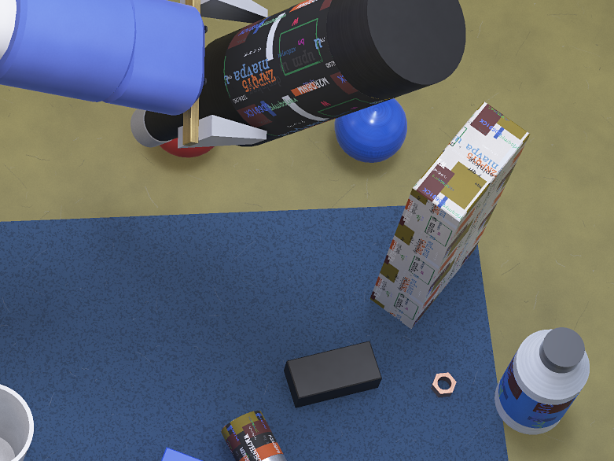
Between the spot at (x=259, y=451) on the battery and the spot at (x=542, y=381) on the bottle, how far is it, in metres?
0.21 metres.
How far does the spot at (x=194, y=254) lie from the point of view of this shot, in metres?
1.62 metres.
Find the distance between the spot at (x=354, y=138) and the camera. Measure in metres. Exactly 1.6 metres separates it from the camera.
1.6 metres.
